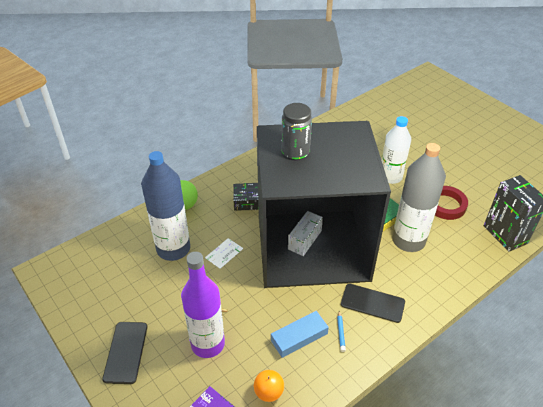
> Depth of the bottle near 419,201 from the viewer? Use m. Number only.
1.321
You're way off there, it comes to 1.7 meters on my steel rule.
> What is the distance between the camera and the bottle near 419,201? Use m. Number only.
1.7
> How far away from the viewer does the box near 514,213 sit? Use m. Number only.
1.782
